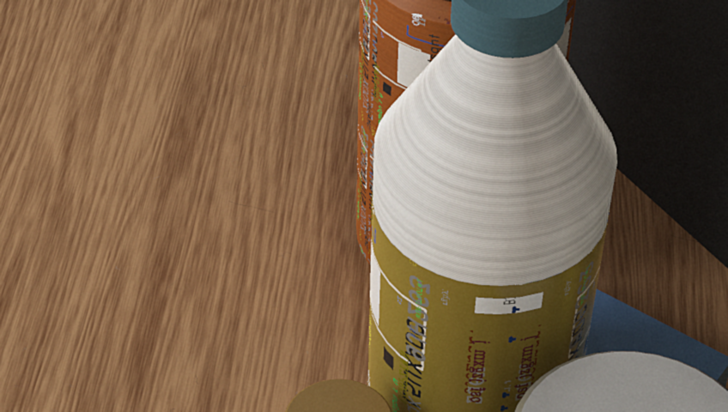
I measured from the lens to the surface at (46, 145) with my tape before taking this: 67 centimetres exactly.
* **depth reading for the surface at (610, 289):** 61.9 centimetres
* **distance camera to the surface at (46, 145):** 67 centimetres
